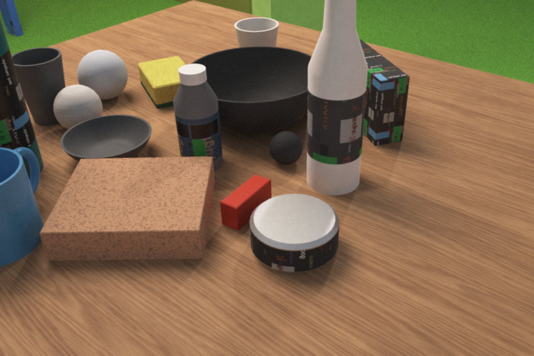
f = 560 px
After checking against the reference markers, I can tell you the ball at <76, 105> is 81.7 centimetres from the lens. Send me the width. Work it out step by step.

Depth ≈ 81.7 cm (from the question)
Endpoints: (54, 113), (98, 95)
Span in pixels = √((98 − 54)² + (113 − 95)²) = 48 px
Physical span = depth × span in pixels ÷ focal length = 81.7 × 48 ÷ 560 = 7.0 cm
